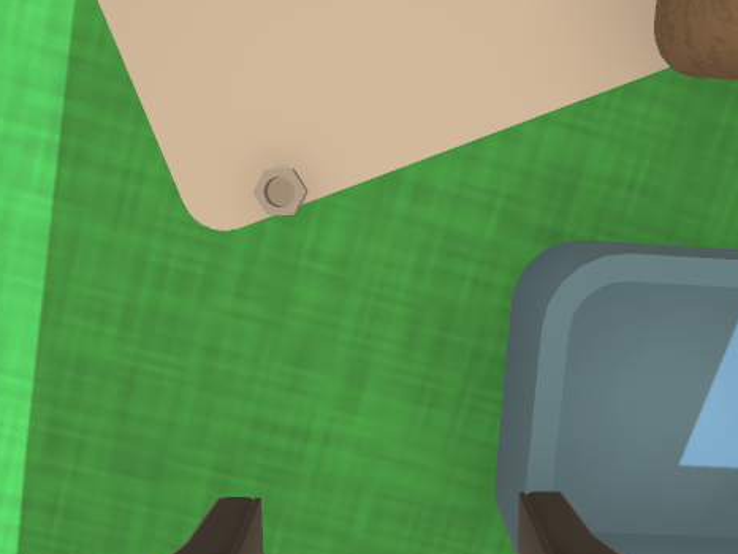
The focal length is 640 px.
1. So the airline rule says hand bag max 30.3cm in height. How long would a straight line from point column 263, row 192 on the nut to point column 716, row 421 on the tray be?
About 15.4cm.
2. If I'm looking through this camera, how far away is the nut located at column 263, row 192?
It's 17.9cm away.
